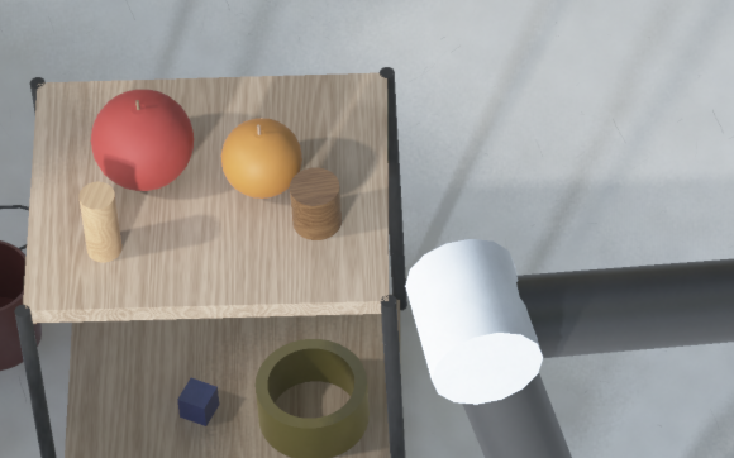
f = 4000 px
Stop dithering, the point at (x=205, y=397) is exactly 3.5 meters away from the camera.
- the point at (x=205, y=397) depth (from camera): 3.5 meters
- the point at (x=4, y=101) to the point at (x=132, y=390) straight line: 0.4 meters
